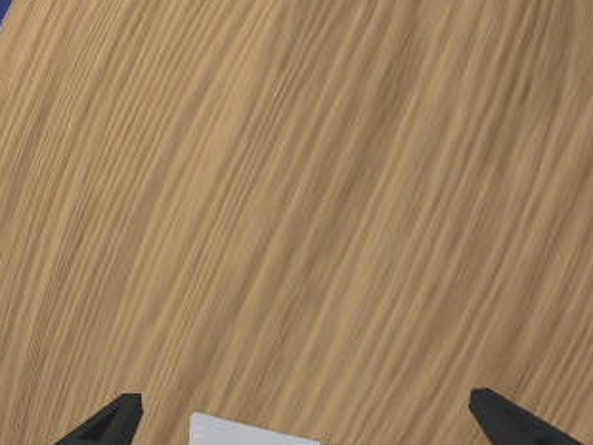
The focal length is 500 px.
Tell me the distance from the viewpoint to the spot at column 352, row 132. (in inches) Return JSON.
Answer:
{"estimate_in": 9}
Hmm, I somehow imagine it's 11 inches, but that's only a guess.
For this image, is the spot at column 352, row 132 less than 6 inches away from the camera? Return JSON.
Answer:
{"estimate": false}
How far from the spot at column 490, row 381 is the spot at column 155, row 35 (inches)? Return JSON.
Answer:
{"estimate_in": 10}
